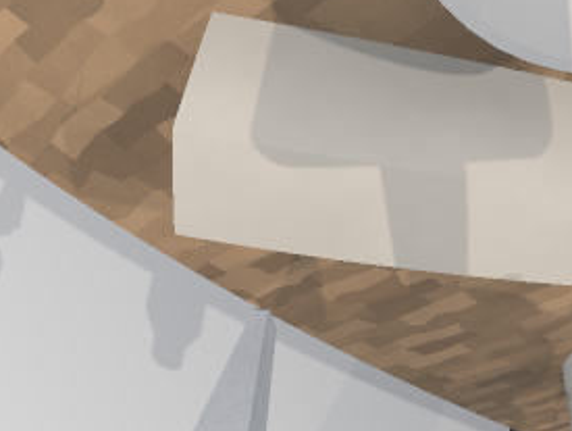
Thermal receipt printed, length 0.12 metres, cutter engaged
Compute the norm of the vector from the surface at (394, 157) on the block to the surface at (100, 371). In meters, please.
0.486 metres
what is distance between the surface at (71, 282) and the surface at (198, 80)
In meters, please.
0.473 metres
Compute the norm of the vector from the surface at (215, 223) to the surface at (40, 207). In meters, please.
0.468 metres
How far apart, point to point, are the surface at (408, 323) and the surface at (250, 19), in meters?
0.152 metres
